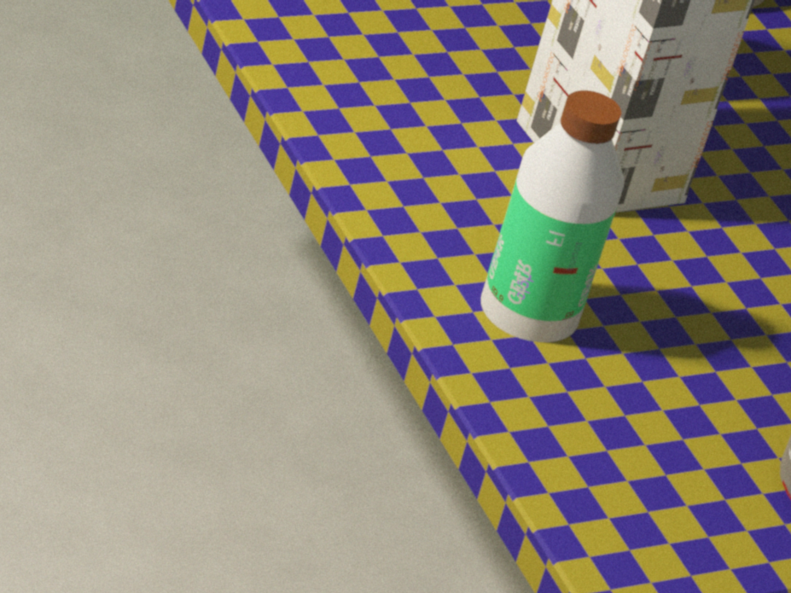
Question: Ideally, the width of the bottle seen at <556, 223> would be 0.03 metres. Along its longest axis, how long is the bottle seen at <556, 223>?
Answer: approximately 0.14 metres

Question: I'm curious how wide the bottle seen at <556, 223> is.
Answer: approximately 0.05 metres

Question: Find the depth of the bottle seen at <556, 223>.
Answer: approximately 1.54 metres

